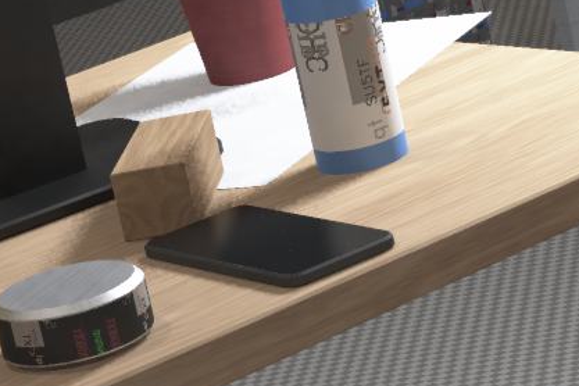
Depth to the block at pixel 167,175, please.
It's 191 cm away.
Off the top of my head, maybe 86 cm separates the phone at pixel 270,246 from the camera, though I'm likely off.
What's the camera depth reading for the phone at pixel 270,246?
The camera is 182 cm from the phone at pixel 270,246.
